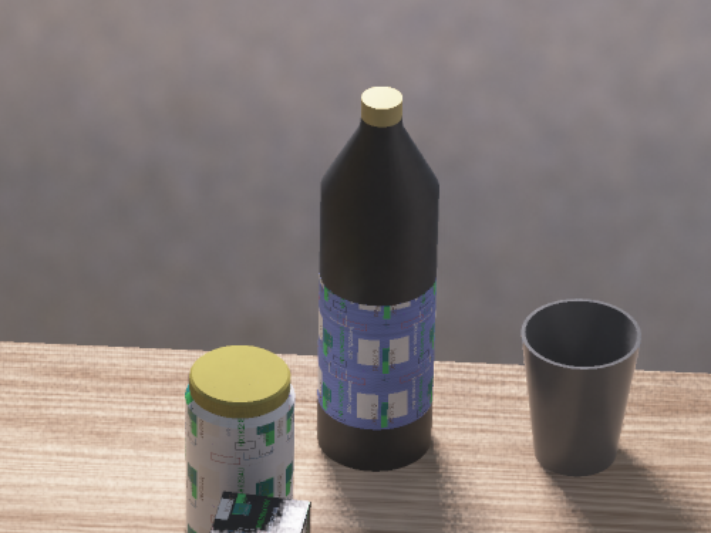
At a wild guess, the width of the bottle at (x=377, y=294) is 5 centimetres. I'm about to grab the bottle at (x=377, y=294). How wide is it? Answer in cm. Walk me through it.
Depth ≈ 386.3 cm
Opposite edges: (319, 278), (435, 280)
Apparent size = √((435 − 319)² + (280 − 278)²) = 116 px
Focal length ≈ 5200 px
Actual size = depth × apparent size / focal length = 386.3 × 116 / 5200 = 8.6 cm
